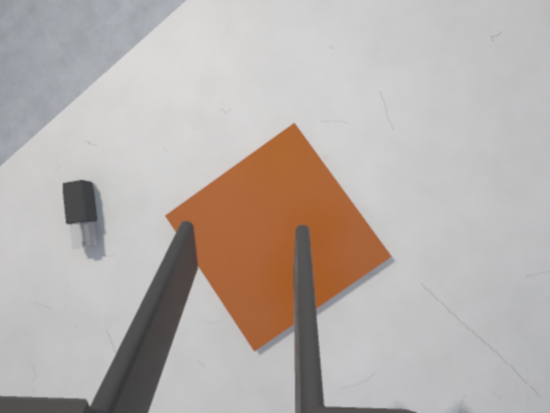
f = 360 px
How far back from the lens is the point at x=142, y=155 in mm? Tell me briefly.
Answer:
Estimated at 224 millimeters.
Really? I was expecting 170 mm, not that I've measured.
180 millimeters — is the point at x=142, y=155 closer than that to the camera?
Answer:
No.
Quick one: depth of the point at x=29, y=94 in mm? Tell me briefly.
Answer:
Somewhere near 1195 millimeters.
